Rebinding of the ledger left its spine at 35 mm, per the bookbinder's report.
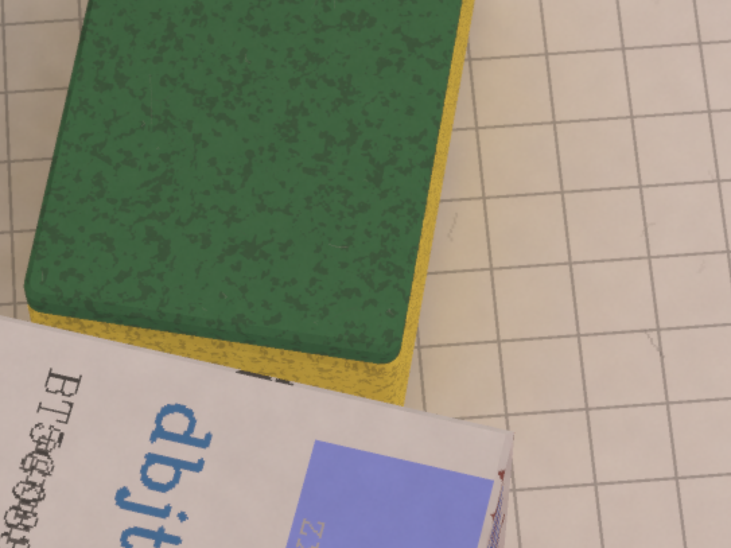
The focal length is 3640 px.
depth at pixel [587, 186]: 592 mm
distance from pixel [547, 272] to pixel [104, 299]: 81 mm
